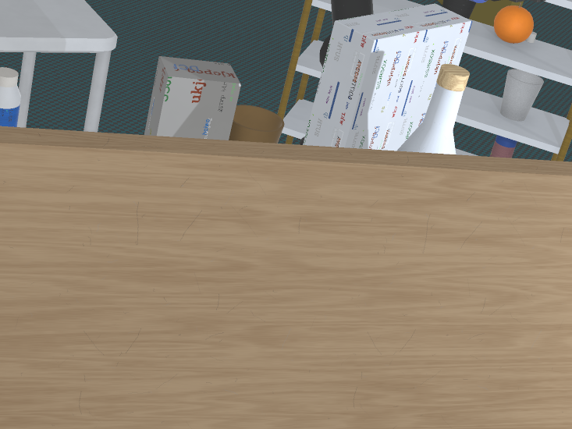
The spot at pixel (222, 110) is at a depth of 1.46 meters.
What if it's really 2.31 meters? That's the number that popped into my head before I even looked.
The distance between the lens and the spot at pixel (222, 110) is 1.46 meters.
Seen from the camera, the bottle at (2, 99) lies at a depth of 1.49 meters.
